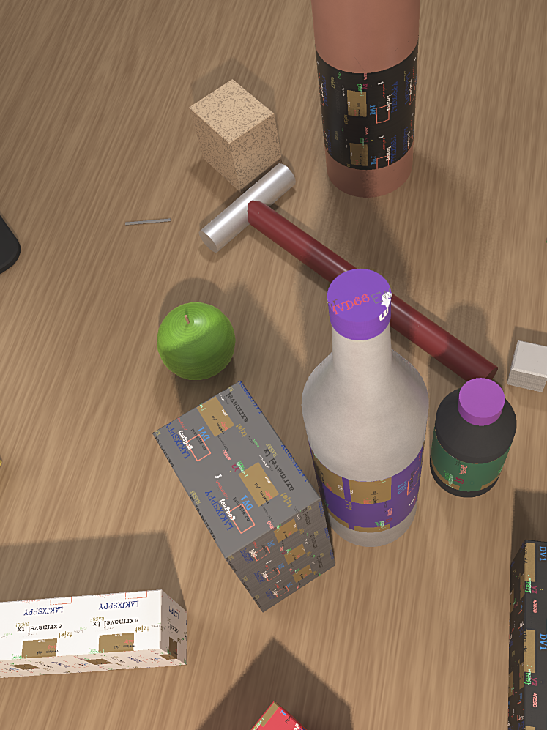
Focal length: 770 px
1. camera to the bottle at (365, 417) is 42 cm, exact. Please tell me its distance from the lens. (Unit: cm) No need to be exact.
42 cm
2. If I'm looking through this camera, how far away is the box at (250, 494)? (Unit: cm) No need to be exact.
46 cm
